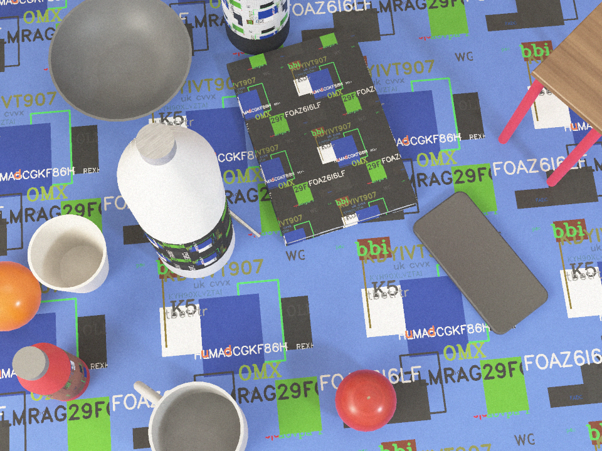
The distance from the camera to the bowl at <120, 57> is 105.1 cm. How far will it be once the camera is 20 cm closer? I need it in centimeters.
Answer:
85.1 cm
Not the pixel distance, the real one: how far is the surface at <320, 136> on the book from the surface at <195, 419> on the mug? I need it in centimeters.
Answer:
Around 34.1 cm
